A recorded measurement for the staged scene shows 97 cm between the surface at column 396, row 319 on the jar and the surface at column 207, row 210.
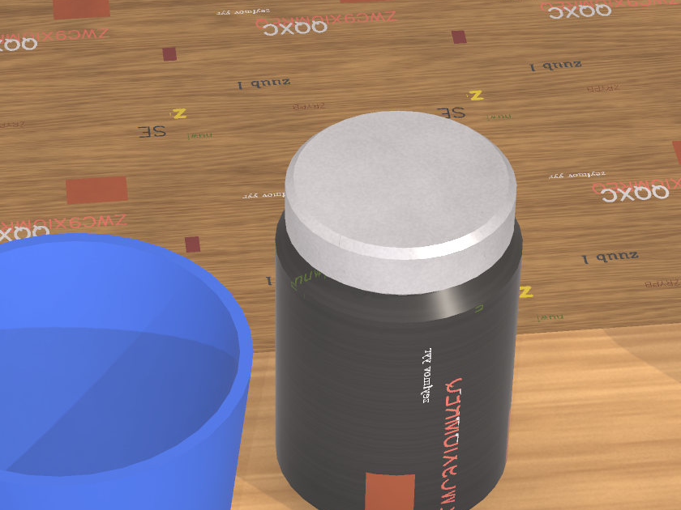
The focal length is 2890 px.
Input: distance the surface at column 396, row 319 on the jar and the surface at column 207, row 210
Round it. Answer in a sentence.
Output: No need to estimate: it's 97 cm.
